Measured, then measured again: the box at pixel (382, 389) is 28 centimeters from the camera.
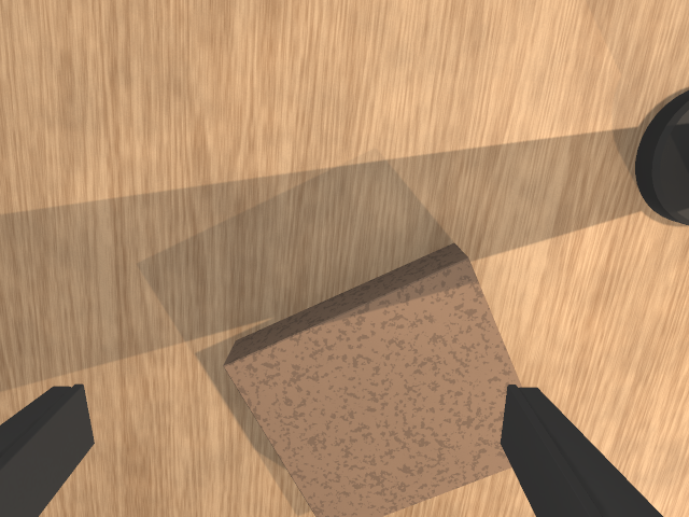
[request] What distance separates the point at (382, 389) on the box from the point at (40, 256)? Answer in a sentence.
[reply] It comes to 23.4 centimeters.
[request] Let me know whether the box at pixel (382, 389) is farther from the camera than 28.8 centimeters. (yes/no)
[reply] No
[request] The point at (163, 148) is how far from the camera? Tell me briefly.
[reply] Depth: 27.4 centimeters.
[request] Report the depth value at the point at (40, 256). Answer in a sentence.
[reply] That's 29.2 centimeters.
